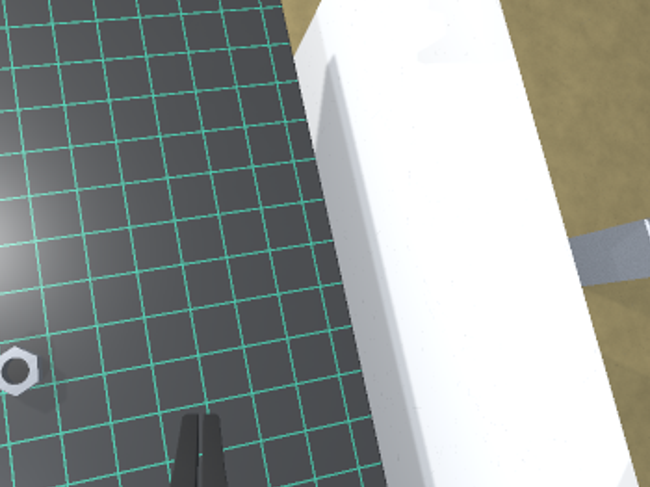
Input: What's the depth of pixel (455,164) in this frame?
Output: 41.9 cm
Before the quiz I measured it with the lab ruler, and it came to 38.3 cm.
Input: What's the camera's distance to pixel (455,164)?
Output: 38.3 cm
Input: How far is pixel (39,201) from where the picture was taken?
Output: 34.7 cm
